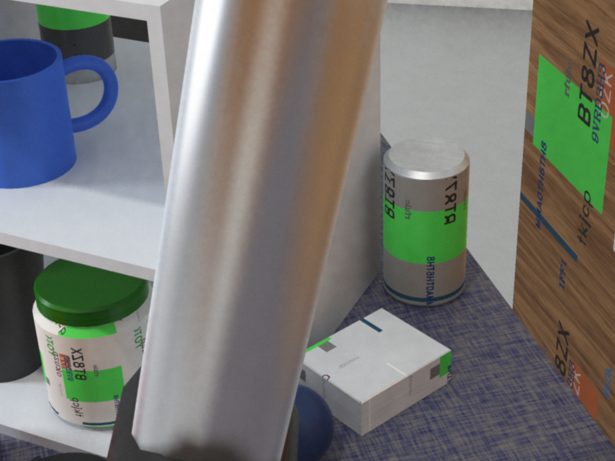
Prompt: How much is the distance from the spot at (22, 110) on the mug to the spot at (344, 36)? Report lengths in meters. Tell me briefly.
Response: Just about 0.416 m.

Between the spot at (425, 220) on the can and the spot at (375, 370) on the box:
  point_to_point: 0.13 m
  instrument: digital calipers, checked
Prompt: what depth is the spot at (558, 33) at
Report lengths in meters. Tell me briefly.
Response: It's 1.195 m away.

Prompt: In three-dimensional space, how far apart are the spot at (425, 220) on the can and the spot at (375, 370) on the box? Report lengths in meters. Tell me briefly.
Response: From what you told me, 0.13 m.

